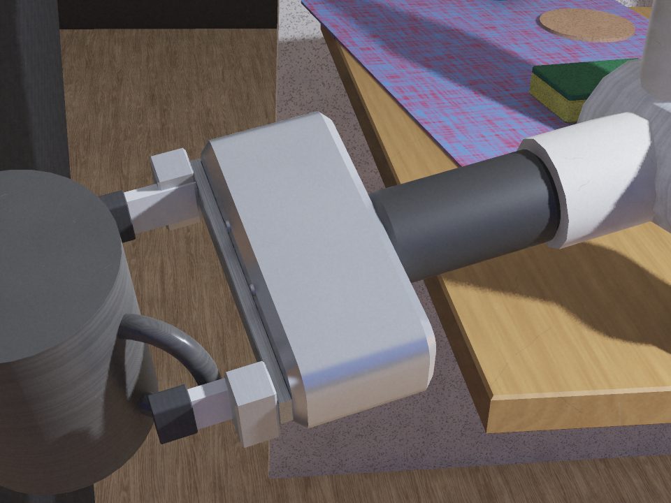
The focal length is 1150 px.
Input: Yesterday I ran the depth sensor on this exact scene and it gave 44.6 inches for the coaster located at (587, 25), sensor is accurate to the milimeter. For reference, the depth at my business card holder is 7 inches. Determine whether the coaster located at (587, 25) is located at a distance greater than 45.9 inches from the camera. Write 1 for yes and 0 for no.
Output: 0
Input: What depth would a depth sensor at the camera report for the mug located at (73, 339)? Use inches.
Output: 14.9 inches from the camera.
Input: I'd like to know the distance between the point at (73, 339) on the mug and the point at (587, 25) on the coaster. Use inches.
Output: I get 34 inches.
